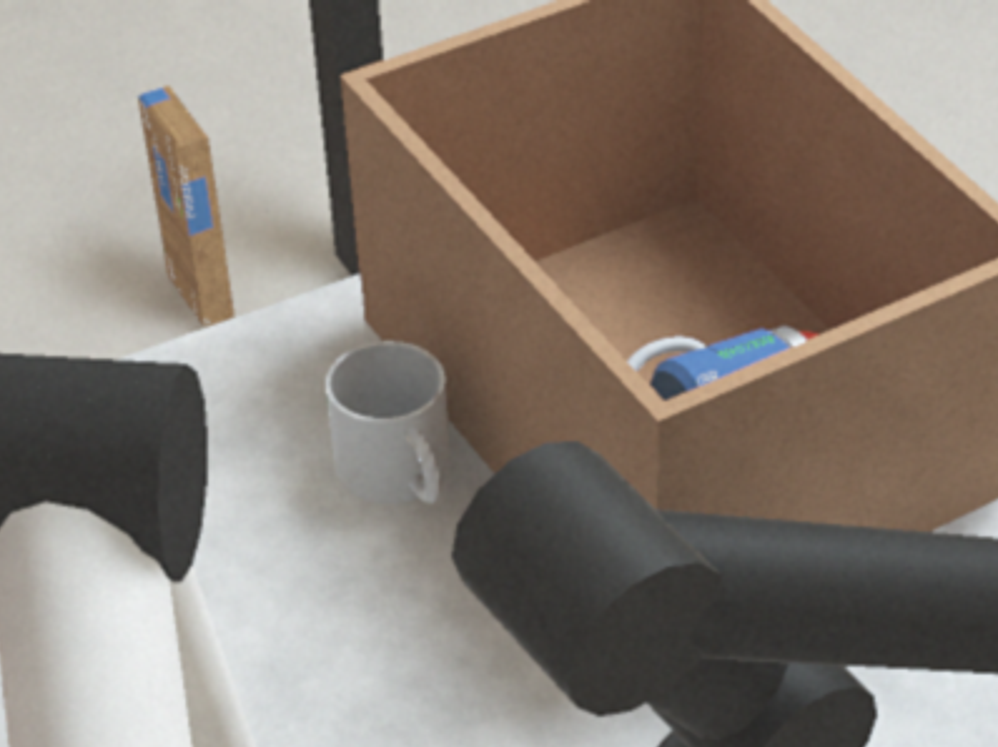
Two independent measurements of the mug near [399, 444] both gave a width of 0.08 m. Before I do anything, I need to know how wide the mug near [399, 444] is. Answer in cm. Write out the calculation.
Actual size = 8.0 cm (from the question)
No estimate is needed, so the answer is 8.0 cm.
